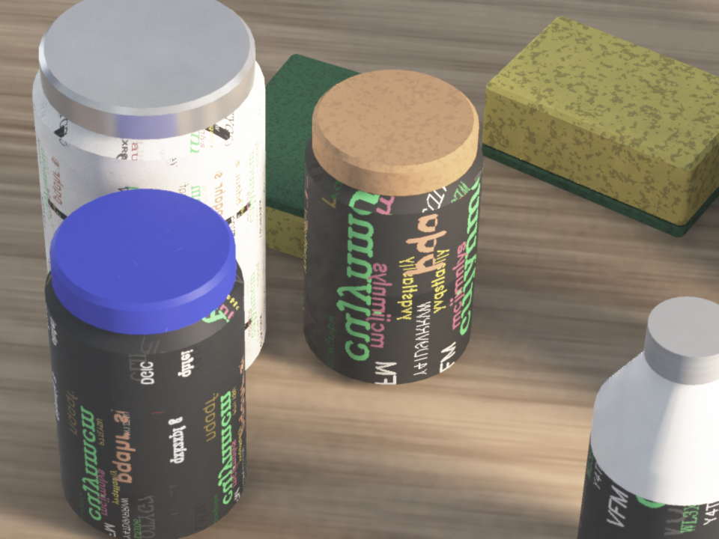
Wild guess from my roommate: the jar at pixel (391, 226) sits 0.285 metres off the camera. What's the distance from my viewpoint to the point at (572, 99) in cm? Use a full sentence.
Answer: The z-distance from the camera to the point at (572, 99) is 104.9 centimeters.
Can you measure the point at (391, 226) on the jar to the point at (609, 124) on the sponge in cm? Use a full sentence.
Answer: In the real scene, the point at (391, 226) on the jar and the point at (609, 124) on the sponge are separated by 17 centimeters, point to point.
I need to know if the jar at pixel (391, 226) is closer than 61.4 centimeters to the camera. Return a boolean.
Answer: false
